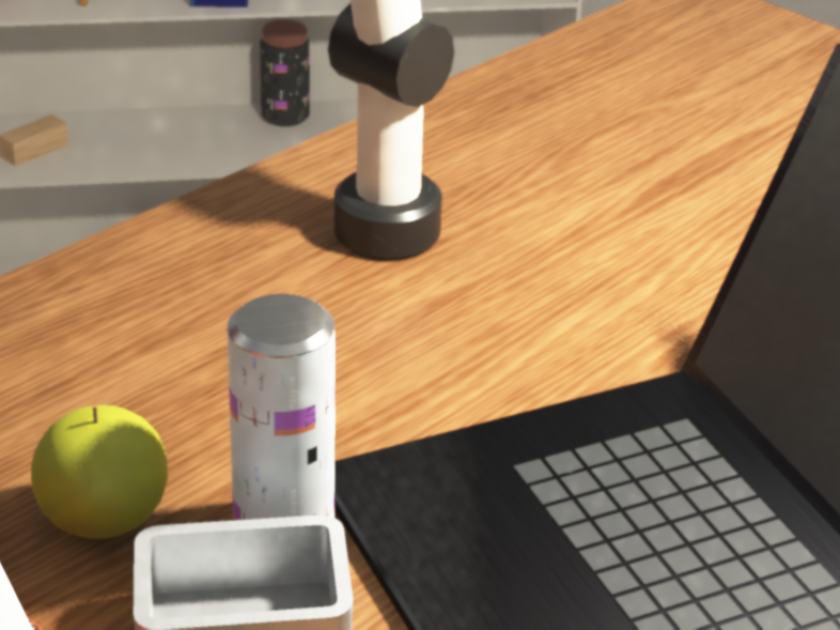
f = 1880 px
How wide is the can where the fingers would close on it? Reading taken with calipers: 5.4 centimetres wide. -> 5.4 centimetres
